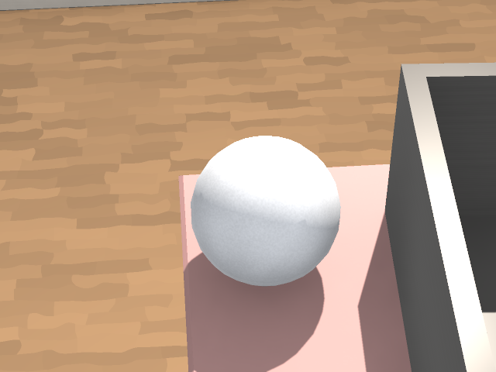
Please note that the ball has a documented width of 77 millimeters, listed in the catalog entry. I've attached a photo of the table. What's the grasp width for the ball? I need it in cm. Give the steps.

True span ~ 7.7 cm (given)
So the width is 7.7 cm.
